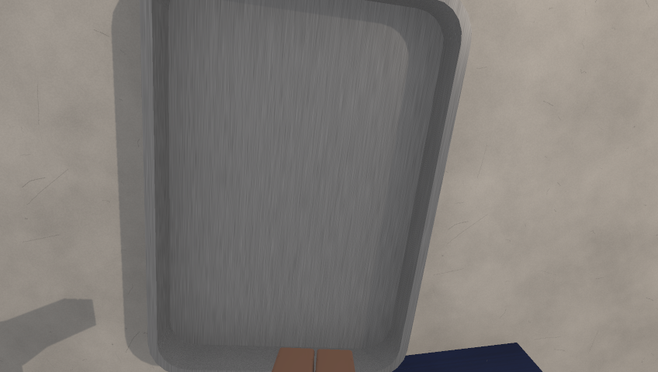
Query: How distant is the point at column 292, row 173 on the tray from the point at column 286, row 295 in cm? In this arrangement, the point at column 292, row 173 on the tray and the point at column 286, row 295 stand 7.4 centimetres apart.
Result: 7.4 centimetres
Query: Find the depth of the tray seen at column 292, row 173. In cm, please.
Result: 18.5 centimetres
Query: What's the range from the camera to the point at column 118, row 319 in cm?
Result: 20.1 centimetres
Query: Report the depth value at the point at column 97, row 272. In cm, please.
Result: 19.2 centimetres
